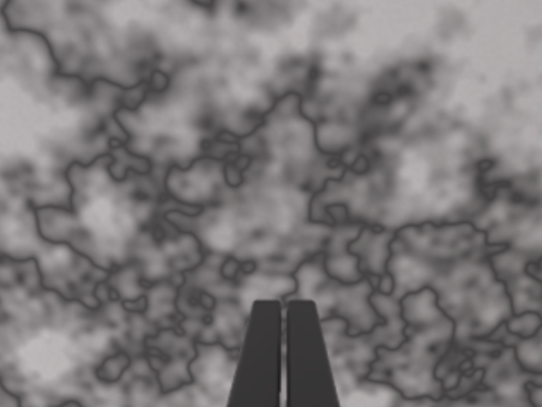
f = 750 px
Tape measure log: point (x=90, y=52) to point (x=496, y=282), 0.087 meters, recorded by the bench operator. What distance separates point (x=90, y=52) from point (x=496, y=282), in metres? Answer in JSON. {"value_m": 0.087}
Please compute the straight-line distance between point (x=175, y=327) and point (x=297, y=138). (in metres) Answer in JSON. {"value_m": 0.046}
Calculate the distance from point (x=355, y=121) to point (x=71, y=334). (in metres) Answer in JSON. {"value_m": 0.071}
